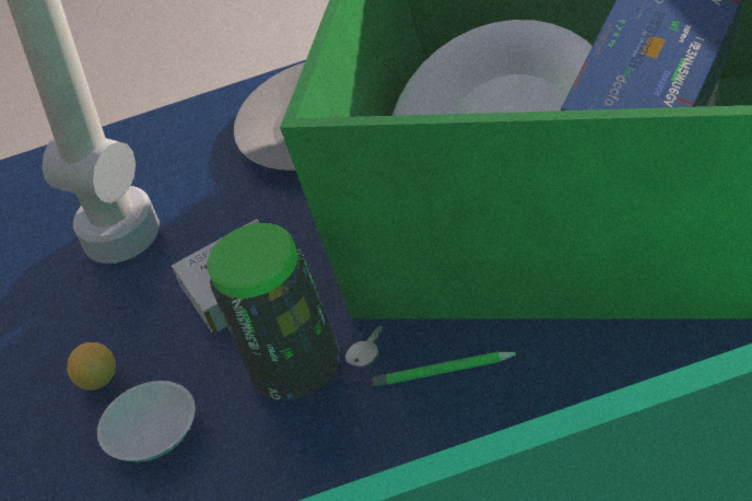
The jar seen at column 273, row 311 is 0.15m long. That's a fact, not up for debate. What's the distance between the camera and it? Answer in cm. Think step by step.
Actual size = 15.0 cm, as given
Opposite edges: (238, 229), (308, 393)
Apparent size = √((308 − 238)² + (393 − 229)²) = 178 px
Focal length ≈ 1960 px
Distance from the camera = focal length × actual size ÷ apparent size = 1960 × 15.0 ÷ 178 = 165.2 cm
